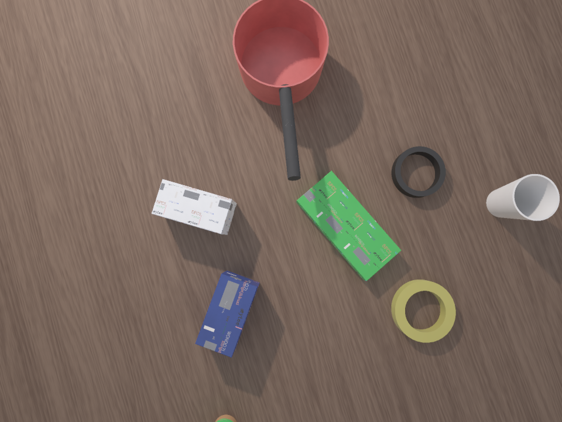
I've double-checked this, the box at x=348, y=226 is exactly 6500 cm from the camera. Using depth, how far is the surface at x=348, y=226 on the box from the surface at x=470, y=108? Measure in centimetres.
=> 34.8 cm.
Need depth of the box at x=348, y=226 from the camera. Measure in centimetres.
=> It looks closer to 70 cm, so I'd double-check that 6500 cm.
